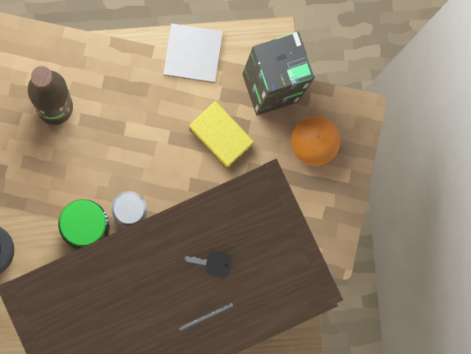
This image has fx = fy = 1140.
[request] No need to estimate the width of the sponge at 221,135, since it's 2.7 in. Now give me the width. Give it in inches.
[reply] 2.7 in
